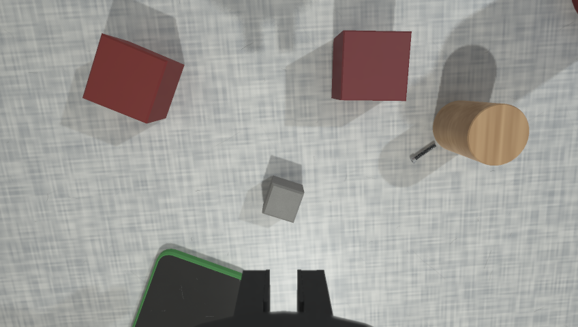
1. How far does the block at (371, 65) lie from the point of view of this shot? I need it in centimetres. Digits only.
21
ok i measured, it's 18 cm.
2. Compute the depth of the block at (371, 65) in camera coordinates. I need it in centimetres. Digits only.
18
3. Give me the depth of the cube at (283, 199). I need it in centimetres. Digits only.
21
